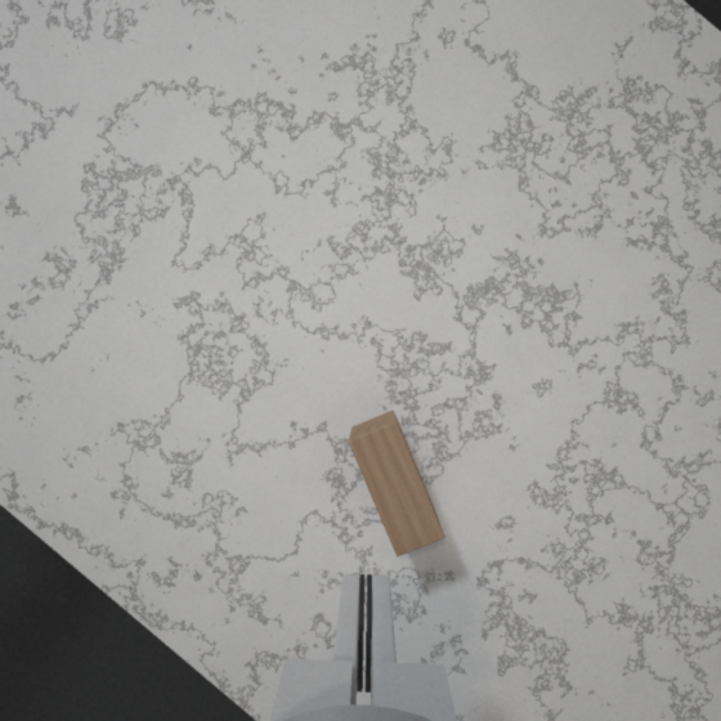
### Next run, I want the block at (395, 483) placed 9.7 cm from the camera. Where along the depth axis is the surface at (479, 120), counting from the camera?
32.1 cm

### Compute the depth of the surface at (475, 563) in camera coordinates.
33.3 cm

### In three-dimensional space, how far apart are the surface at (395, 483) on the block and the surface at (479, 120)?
26.3 cm

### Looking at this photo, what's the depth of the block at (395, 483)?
28 cm

